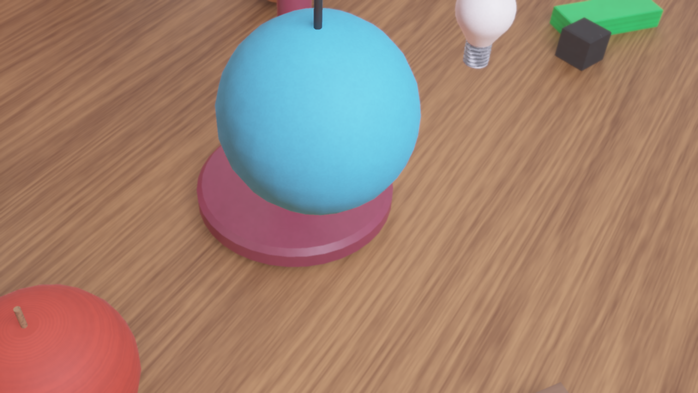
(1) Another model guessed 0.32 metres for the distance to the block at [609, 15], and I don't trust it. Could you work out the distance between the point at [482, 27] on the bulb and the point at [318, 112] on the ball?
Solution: Around 0.13 metres, point to point.
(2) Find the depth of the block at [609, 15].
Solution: Roughly 0.56 metres from the viewpoint.
